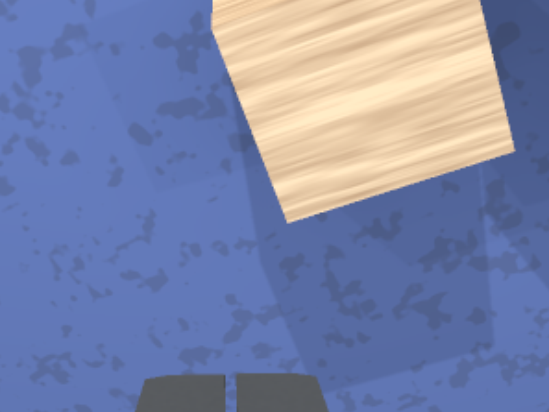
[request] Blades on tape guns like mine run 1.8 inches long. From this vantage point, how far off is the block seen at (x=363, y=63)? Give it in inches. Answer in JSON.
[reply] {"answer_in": 4.6}
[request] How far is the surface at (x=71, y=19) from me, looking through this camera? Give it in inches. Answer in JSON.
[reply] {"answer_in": 5.3}
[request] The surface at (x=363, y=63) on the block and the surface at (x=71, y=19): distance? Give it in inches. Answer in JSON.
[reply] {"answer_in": 2}
